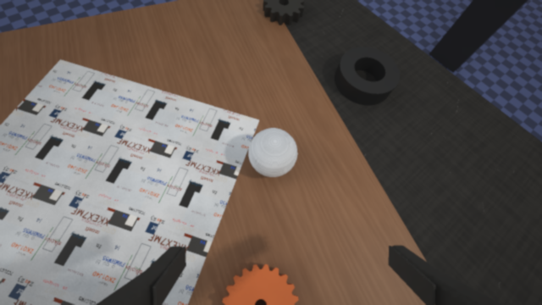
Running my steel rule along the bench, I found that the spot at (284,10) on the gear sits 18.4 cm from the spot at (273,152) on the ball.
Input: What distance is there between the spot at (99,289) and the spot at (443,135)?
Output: Straight line: 30.1 cm.
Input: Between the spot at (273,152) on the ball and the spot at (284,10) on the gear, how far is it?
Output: Based on your figure, 18.4 cm.
